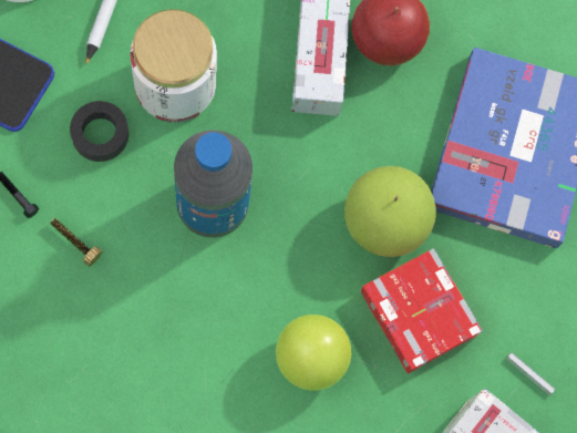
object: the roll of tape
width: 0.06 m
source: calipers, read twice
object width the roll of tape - 0.06 m
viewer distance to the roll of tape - 1.43 m
